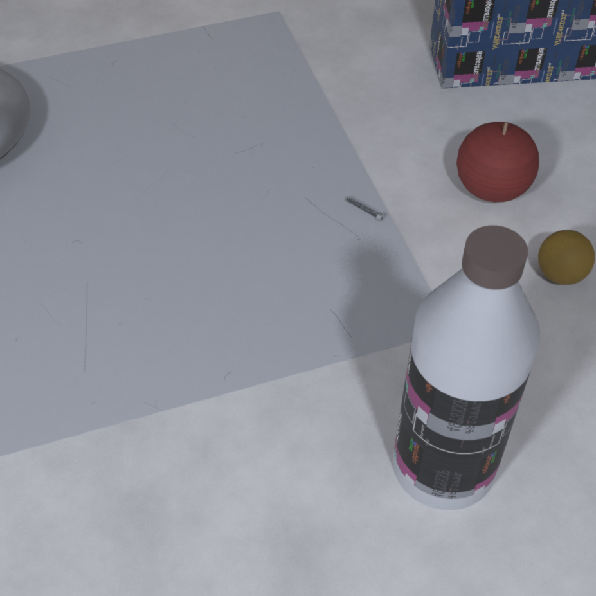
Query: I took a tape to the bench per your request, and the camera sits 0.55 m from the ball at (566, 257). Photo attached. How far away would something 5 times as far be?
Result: 2.75 m
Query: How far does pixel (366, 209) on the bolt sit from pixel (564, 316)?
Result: ~0.131 m
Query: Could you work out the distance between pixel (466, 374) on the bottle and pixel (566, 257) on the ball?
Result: ~0.18 m
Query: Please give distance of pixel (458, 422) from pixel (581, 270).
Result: ~0.169 m
